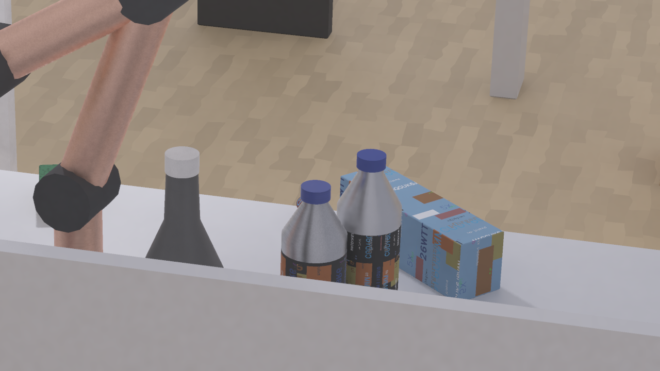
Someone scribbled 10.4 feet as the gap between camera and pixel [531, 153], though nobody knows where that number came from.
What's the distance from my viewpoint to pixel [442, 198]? 7.4 feet, roughly.
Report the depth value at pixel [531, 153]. Maybe 14.5 feet.
